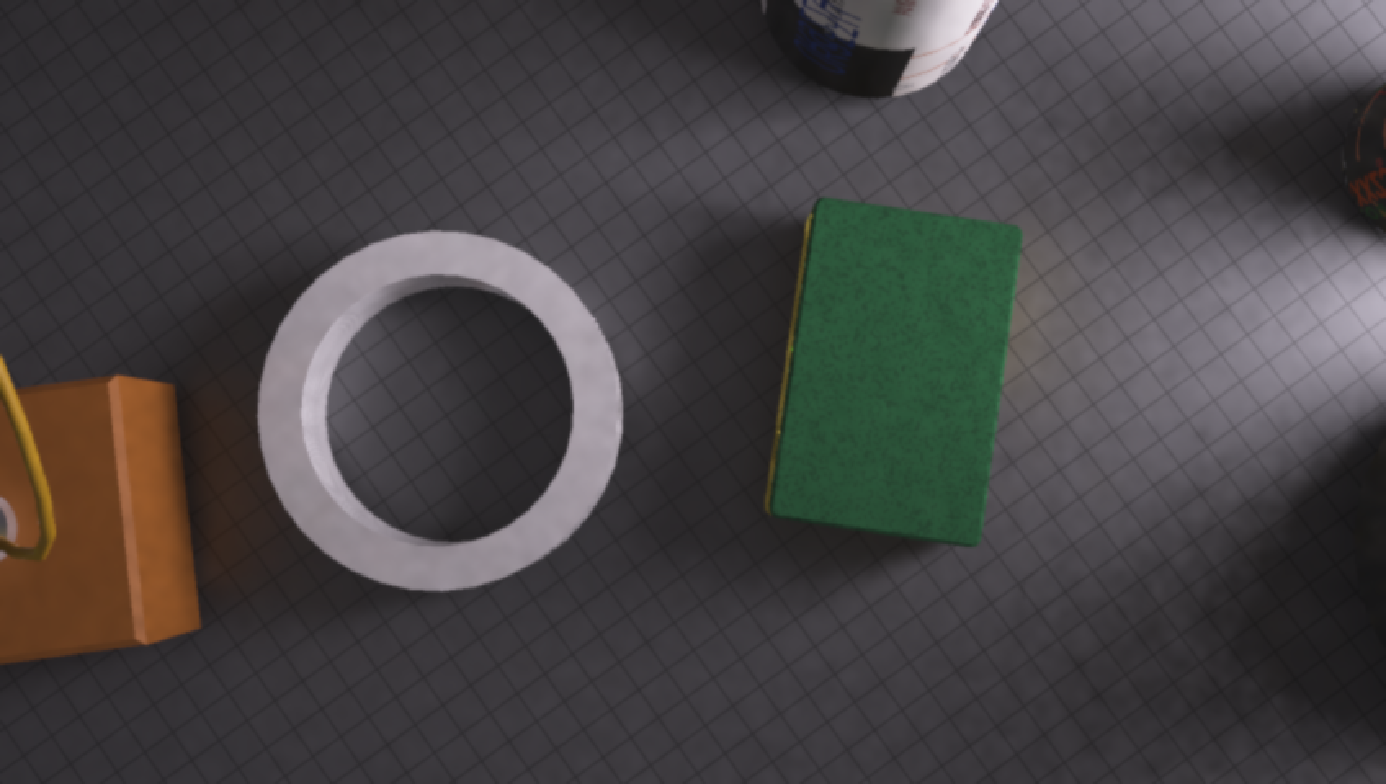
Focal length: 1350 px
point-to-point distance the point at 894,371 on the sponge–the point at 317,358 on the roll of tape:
16 cm.
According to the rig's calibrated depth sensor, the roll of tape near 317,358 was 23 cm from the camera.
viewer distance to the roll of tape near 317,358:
23 cm.
